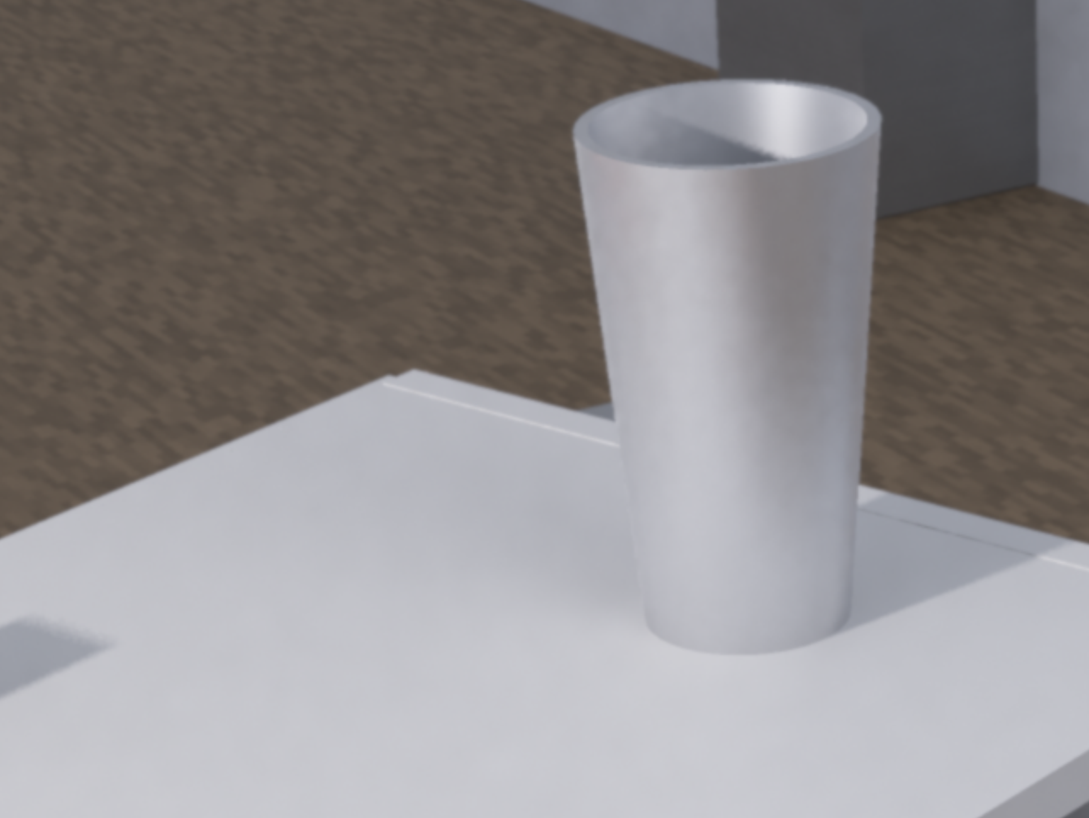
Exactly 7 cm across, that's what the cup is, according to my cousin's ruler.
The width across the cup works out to 7 cm.
